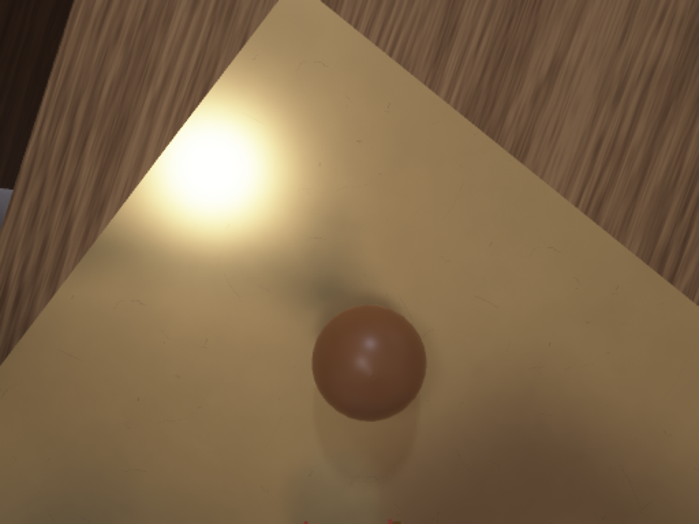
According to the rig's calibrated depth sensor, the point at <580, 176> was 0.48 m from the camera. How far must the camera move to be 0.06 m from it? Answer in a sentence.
It works out to 0.42 m.
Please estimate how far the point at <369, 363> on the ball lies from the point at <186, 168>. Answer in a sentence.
It comes to 0.228 m.
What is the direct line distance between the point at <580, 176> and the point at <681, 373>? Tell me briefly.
0.199 m
